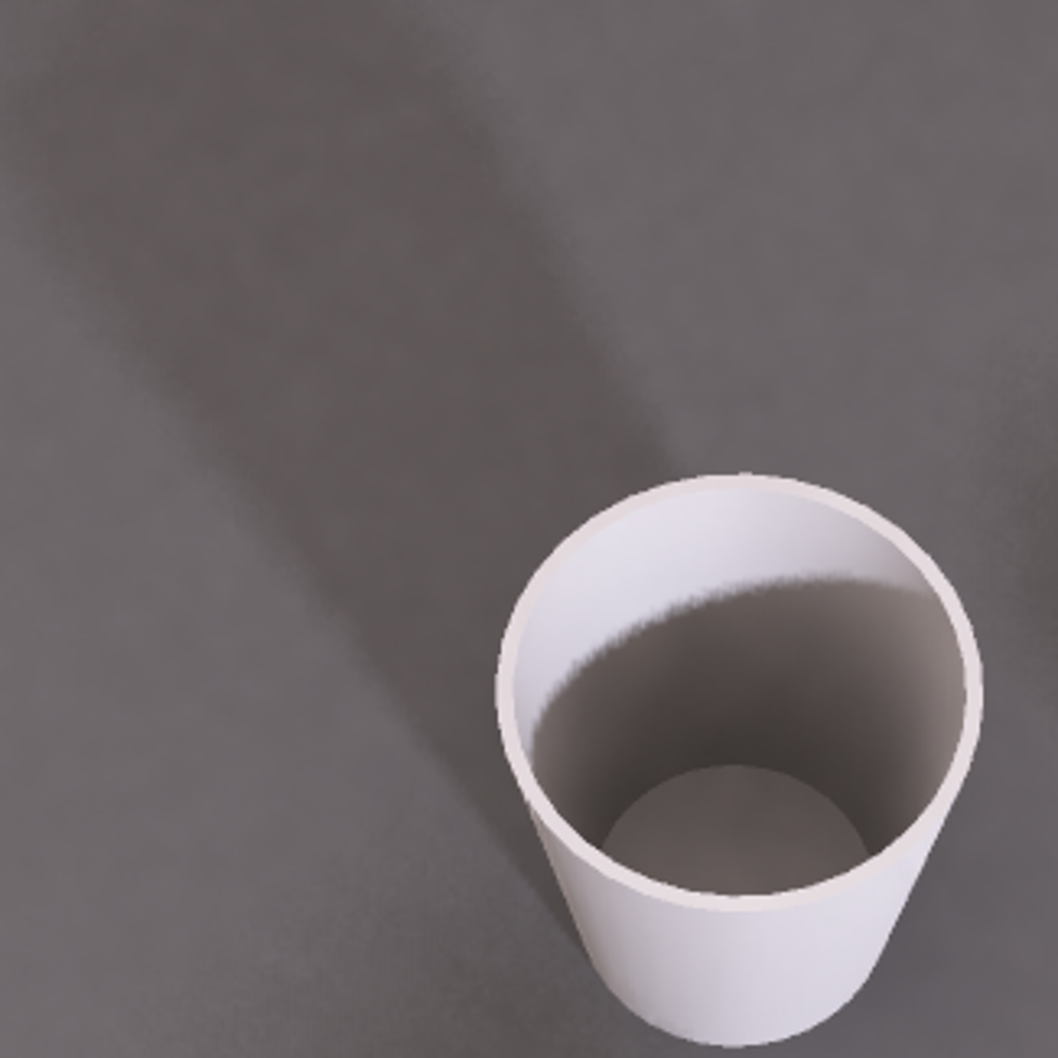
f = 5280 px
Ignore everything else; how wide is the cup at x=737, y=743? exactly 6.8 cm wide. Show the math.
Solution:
True size = 6.8 cm (from the question)
There's nothing to calculate: the width is 6.8 cm.
